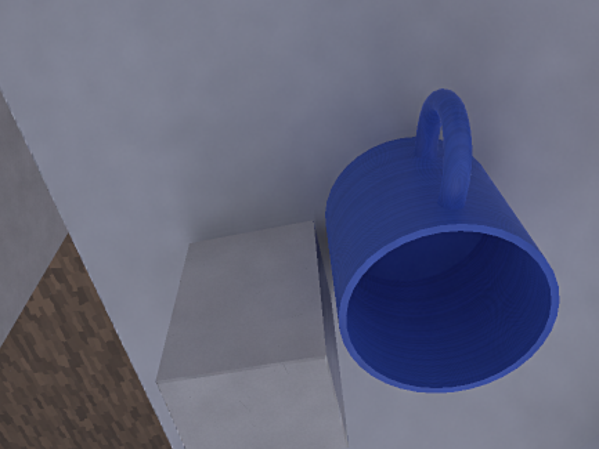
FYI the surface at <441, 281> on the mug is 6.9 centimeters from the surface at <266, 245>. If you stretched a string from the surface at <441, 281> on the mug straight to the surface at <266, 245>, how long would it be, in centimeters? 6.9 centimeters
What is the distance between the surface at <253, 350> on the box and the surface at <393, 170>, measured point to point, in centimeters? 7.1 centimeters
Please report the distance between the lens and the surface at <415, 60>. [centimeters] 19.5 centimeters
